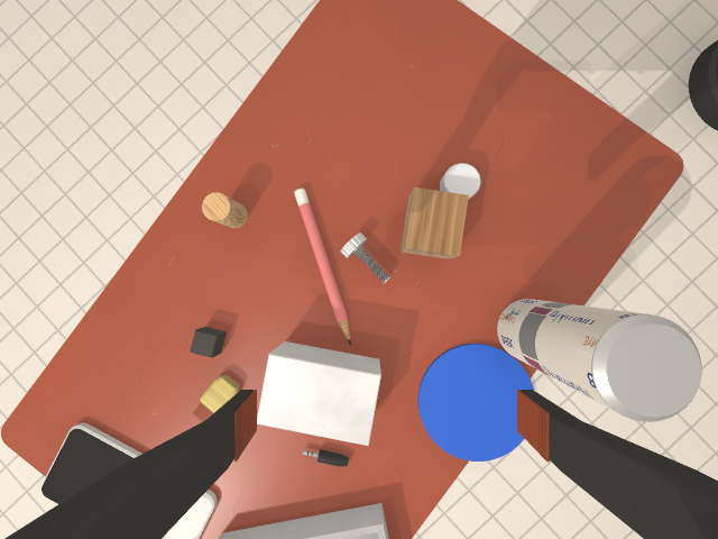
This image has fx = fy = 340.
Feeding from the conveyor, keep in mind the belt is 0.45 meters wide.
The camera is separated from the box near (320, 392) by 0.25 meters.
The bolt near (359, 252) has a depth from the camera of 0.29 meters.
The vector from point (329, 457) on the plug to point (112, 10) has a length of 0.45 meters.
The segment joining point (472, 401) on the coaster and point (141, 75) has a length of 0.42 meters.
